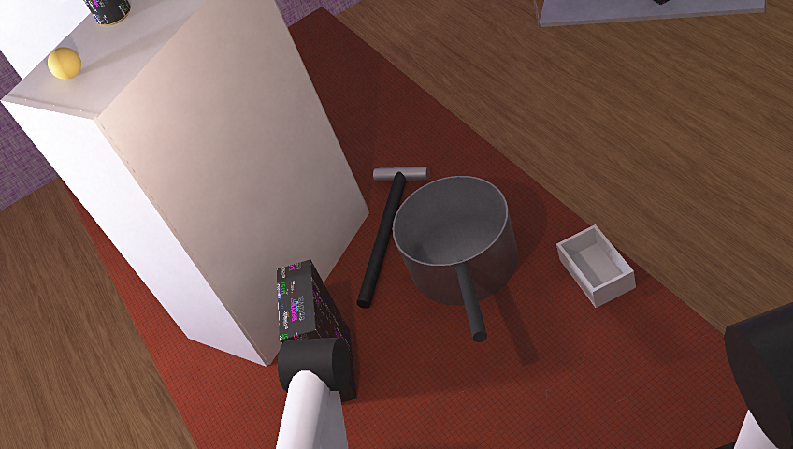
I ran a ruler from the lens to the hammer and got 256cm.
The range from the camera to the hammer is 256cm.
